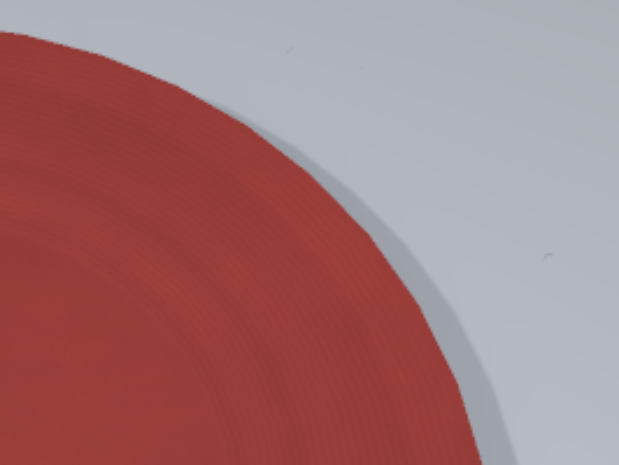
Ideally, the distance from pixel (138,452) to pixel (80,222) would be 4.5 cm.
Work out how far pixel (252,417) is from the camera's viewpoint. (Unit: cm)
about 21.2 cm

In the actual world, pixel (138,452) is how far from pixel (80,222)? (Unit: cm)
about 5.9 cm

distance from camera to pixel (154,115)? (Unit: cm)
about 24.4 cm

